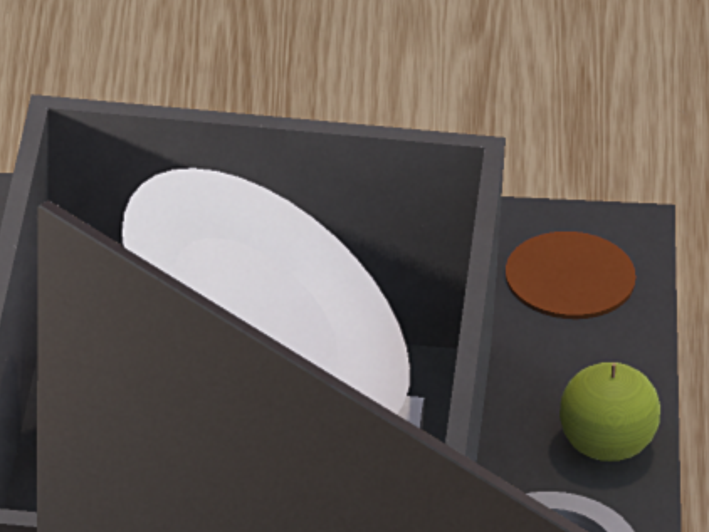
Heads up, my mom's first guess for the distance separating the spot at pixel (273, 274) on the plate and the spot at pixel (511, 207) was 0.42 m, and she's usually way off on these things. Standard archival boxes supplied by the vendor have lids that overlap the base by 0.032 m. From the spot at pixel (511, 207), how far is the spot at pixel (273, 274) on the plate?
~0.33 m
